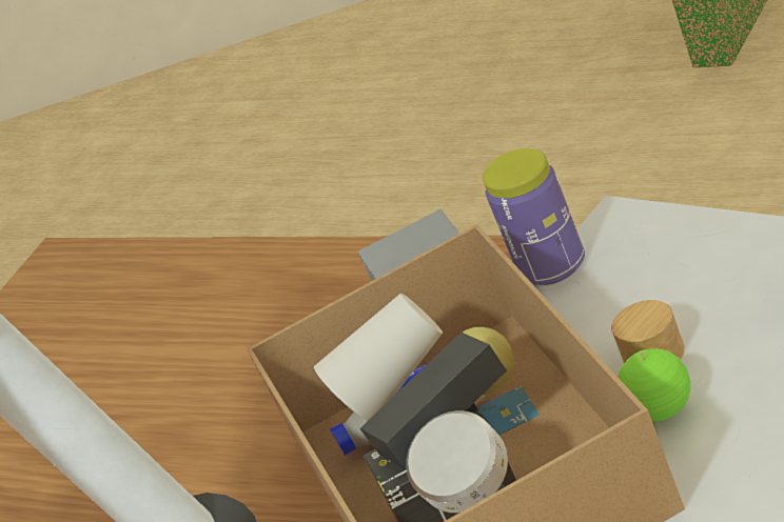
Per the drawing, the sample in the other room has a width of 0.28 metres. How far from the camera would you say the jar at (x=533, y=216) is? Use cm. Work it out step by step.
True size: about 7.2 cm
Endpoints: (500, 230), (566, 203)
Size in the image = sqrt((566 - 500)^2 + (230 - 203)^2) = 71 px
Focal length: about 1900 px
Depth = focal length * true size / size in the image = 1900 * 7.2 / 71 = 192.7 cm
